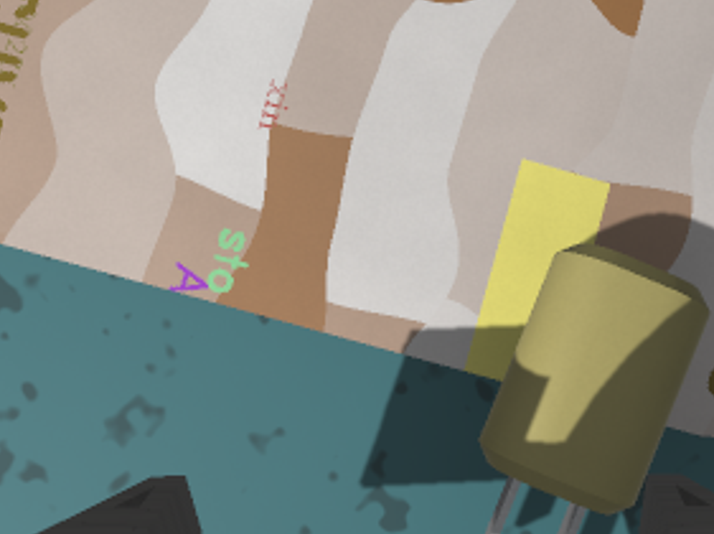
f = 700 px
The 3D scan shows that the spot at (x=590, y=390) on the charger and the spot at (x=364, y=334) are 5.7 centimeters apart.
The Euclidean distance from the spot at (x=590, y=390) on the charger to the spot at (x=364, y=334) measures 5.7 centimeters.
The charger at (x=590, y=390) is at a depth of 13.6 centimeters.
